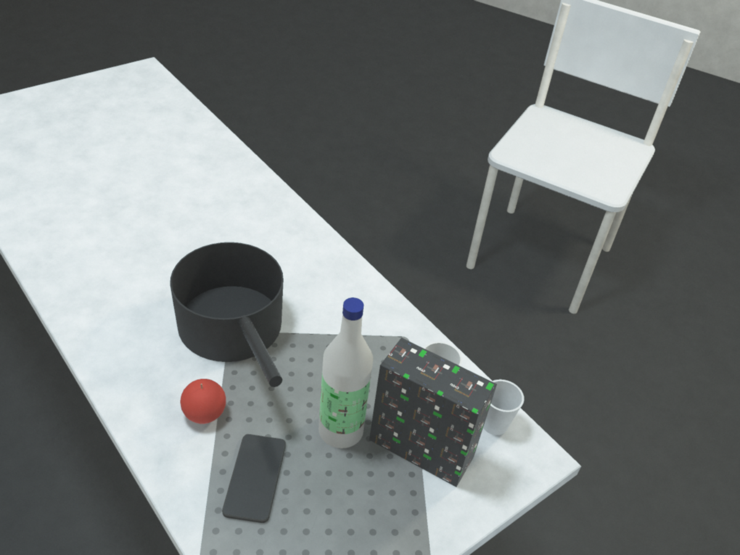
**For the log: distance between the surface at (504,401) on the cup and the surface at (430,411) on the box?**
I get 22.2 cm.

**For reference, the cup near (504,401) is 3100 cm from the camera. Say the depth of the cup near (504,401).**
It looks closer to 131.2 cm, so I'd double-check that 3100 cm.

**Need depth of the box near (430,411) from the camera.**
114.2 cm or so.

